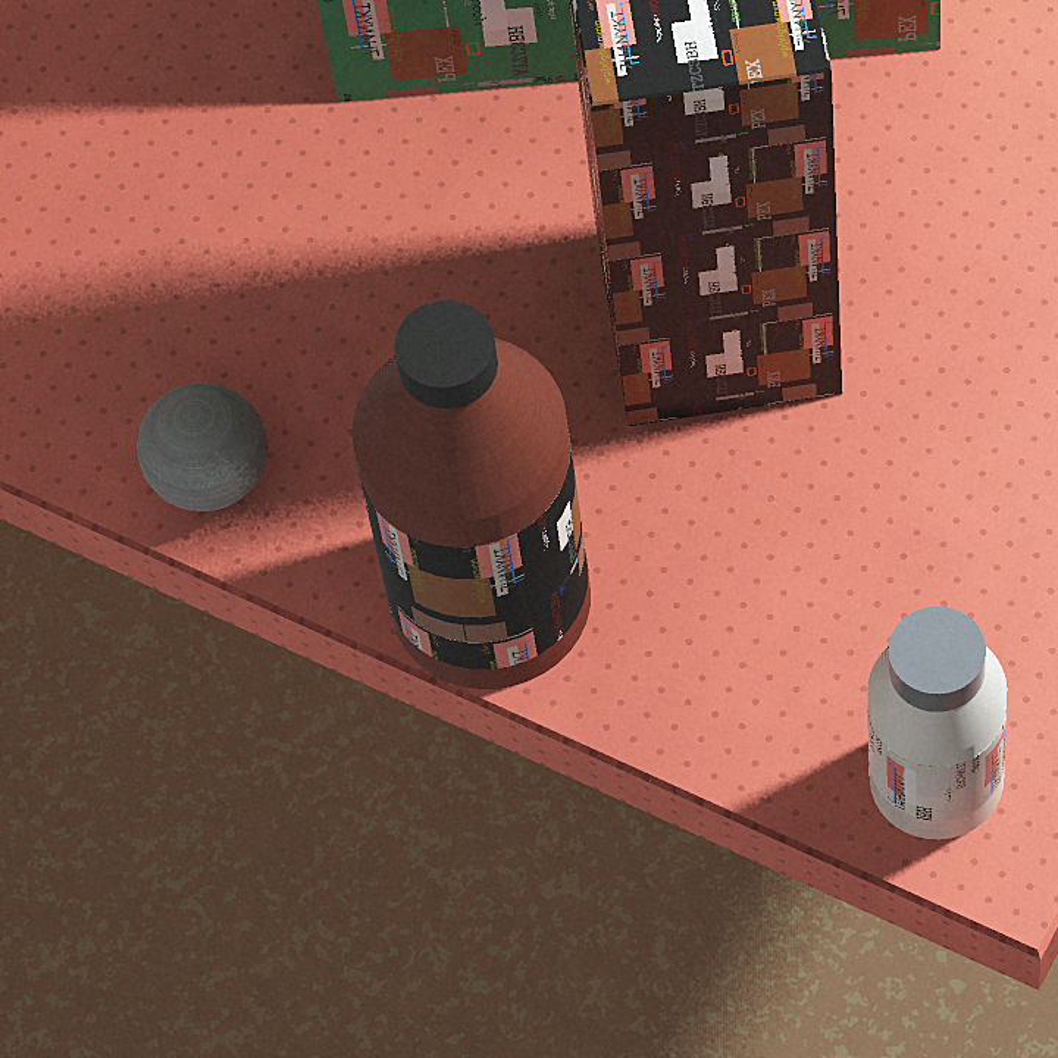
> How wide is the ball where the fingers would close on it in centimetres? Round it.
4 cm
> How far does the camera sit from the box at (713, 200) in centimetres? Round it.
148 cm
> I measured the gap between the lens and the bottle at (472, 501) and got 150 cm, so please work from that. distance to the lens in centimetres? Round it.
150 cm
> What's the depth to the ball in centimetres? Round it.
161 cm
